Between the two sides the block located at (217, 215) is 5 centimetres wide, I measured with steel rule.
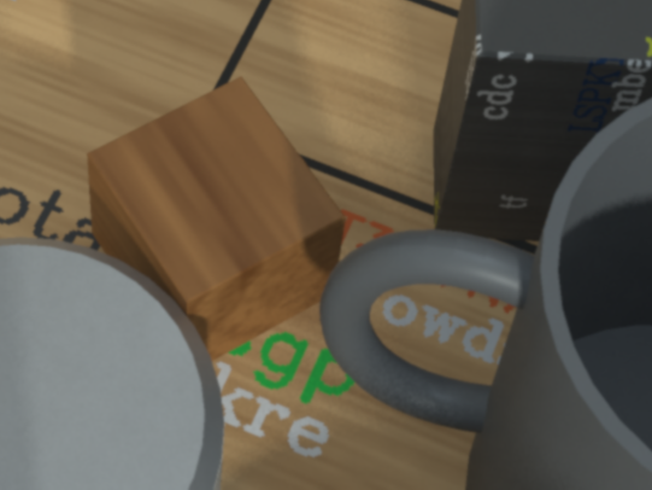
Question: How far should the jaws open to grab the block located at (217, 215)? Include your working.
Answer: Actual span ≈ 5.0 cm (from the question)
No estimate is needed, so the answer is 5.0 cm.
